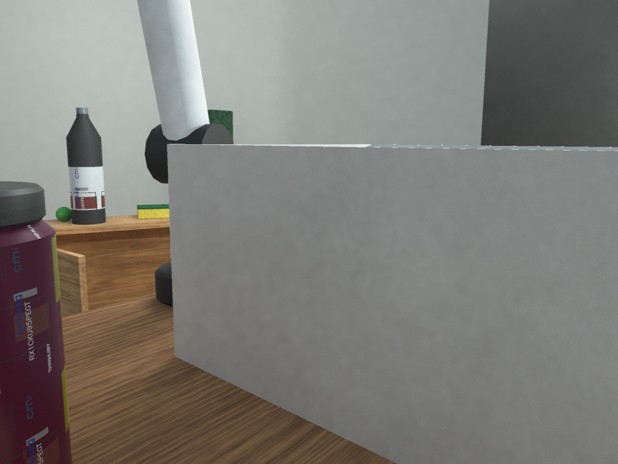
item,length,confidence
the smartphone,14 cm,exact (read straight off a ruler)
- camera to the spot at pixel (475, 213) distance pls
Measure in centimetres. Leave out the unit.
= 24.4
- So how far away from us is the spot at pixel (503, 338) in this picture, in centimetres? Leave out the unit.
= 24.2
